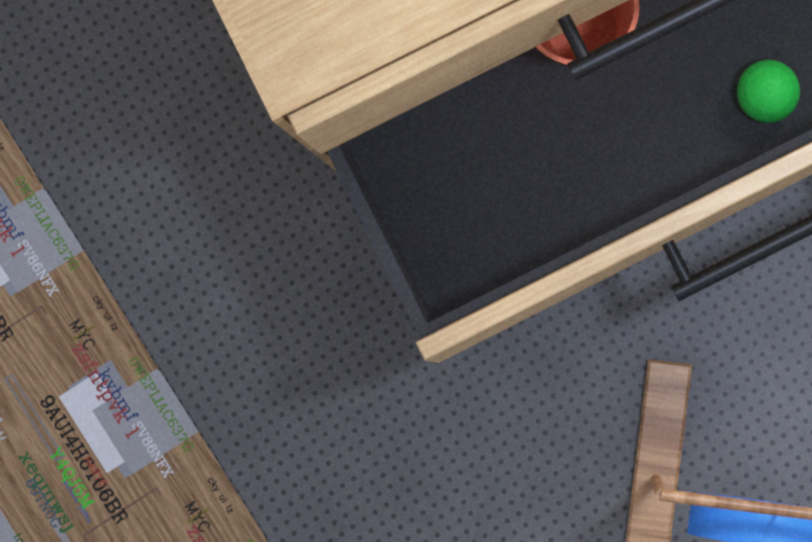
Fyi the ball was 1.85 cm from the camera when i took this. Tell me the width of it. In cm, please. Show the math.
1.85 cm can't be right, so I'll go by the picture.
Distance from the camera ≈ 185.0 cm
Opposite edges: (746, 113), (790, 69)
Size in pixels = √((790 − 746)² + (113 − 69)²) = 62 px
Focal length ≈ 2950 px
True size = distance from the camera × size in pixels / focal length = 185.0 × 62 / 2950 = 3.9 cm
